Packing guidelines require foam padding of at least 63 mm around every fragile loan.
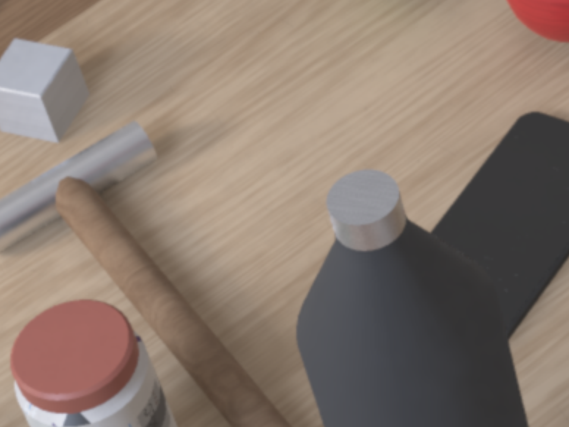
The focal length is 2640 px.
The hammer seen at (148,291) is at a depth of 1447 mm.
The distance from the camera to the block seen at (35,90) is 1550 mm.
